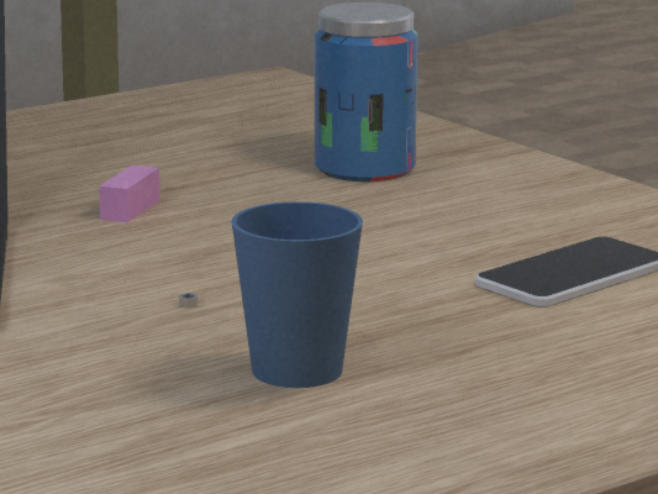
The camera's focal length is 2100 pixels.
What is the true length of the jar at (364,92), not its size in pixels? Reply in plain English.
I'd say 15 cm.
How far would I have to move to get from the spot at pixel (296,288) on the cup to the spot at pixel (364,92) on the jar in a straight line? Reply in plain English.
Roughly 47 cm in a straight line.
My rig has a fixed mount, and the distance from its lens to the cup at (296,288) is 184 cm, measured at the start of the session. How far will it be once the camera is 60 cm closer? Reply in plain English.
Going by the figure you gave, it's 124 cm.
